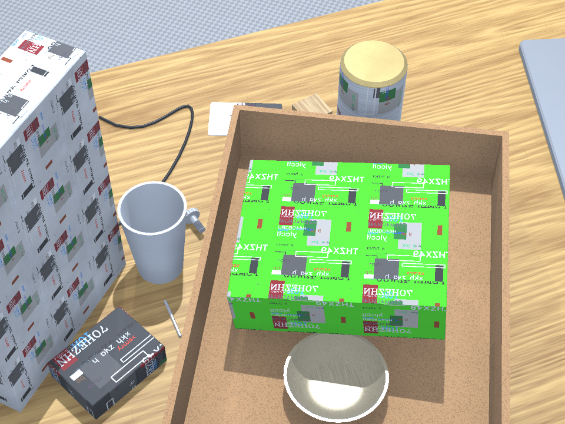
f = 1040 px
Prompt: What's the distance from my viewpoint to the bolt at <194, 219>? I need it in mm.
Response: The depth is 1125 mm.

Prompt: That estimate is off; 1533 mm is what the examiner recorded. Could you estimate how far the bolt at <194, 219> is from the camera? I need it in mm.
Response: Depth: 1533 mm.

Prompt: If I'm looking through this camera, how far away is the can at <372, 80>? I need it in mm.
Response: 1529 mm.

